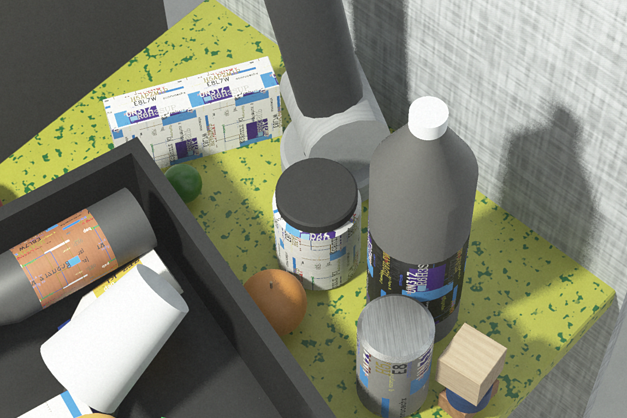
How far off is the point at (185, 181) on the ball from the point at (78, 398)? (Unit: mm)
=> 282 mm.
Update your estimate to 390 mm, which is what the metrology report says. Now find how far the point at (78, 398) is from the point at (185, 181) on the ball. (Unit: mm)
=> 390 mm.
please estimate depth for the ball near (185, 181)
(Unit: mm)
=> 1887 mm.
